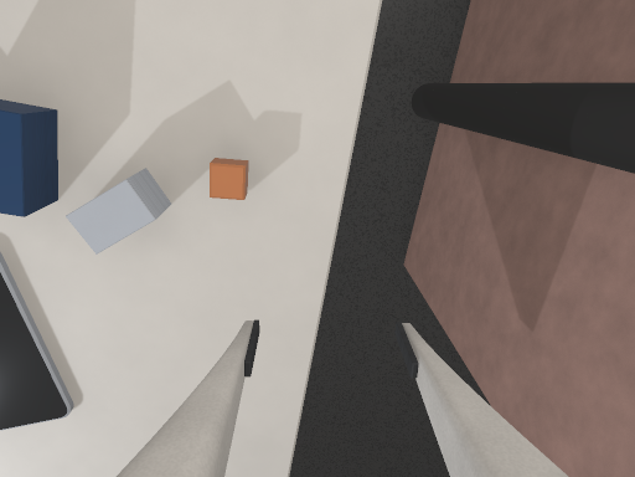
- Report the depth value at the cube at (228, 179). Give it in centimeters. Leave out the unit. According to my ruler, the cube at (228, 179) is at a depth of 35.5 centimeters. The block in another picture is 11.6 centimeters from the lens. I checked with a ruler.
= 35.5
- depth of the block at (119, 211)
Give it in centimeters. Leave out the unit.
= 33.8
